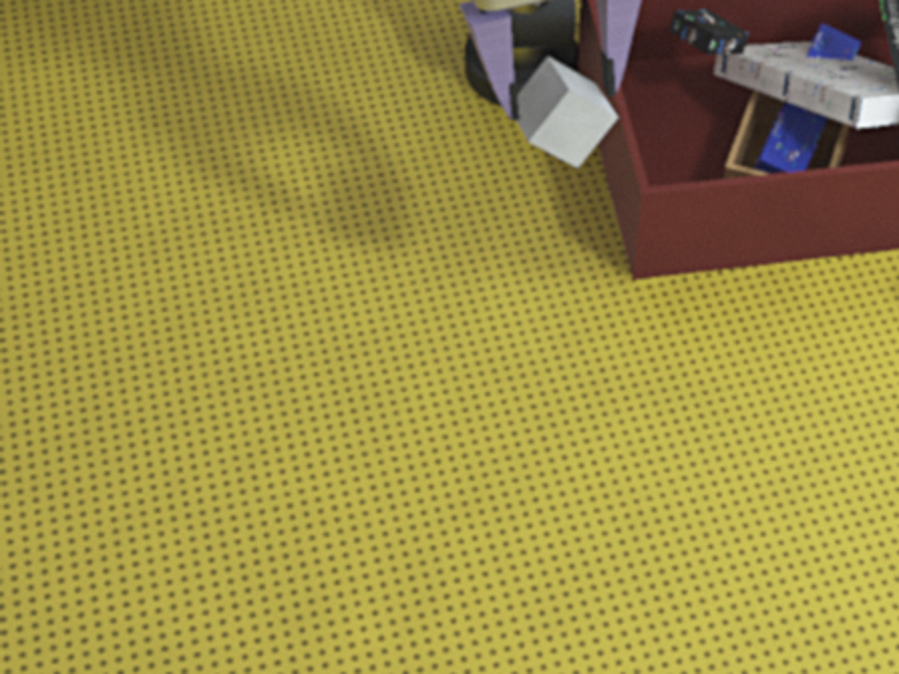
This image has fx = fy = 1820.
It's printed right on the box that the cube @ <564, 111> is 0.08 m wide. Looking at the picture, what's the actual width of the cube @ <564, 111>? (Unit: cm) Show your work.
True size: about 8.0 cm (as stated)
So the width is 8.0 cm.
